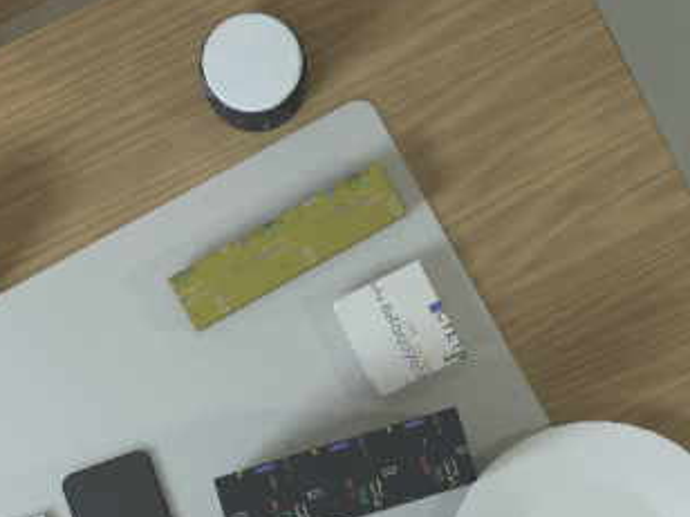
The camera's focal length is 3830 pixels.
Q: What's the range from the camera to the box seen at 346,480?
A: 298 cm or so.
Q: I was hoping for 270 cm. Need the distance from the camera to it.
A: 298 cm, roughly.
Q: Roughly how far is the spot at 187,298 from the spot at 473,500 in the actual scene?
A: Close to 29 cm.
